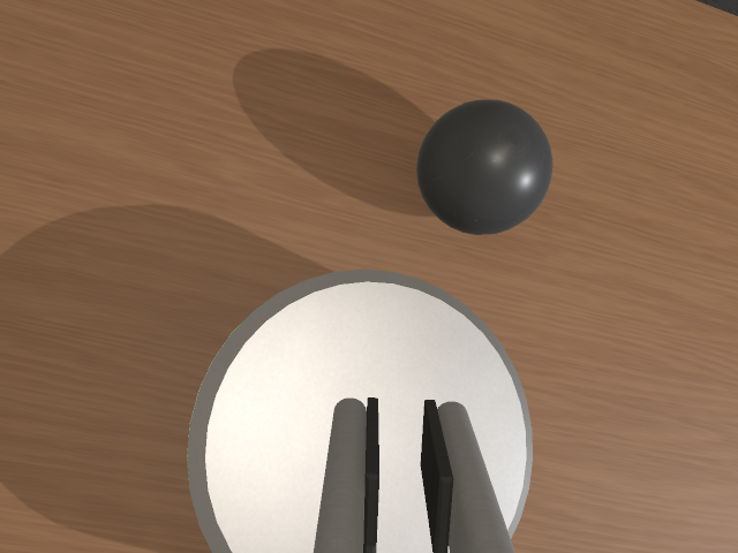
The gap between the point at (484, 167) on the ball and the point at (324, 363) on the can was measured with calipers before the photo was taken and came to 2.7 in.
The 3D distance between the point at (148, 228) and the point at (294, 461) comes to 3.3 in.
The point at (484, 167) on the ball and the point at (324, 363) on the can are 2.7 in apart.
